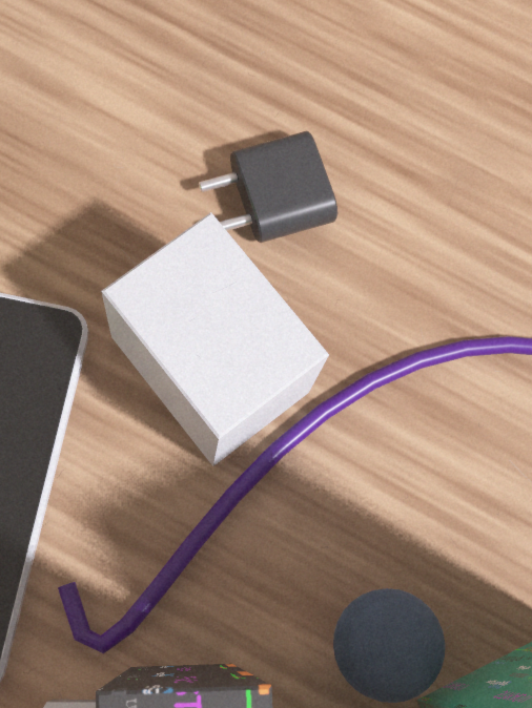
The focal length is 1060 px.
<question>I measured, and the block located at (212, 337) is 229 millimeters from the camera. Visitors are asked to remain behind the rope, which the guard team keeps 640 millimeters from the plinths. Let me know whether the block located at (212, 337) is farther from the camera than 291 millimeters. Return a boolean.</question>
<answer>False</answer>
